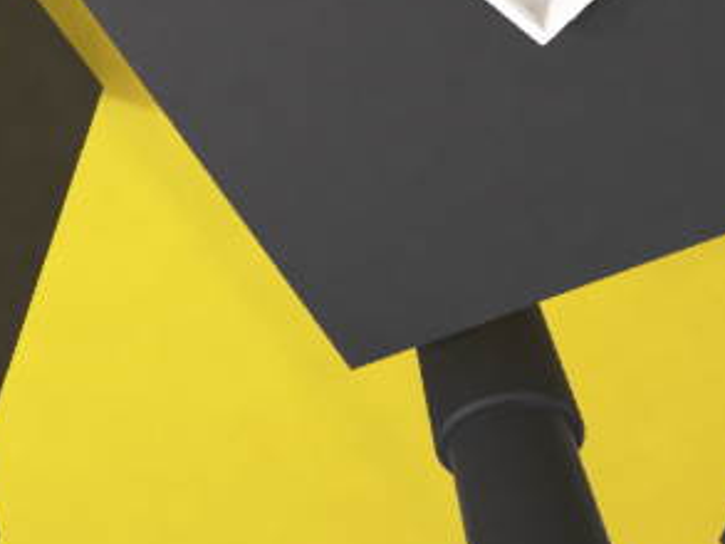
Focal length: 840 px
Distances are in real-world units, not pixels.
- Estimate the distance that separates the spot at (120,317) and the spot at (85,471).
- 0.43 meters.
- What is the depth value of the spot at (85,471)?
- 1.63 meters.
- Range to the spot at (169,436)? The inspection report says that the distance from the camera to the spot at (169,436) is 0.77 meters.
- 0.77 meters.
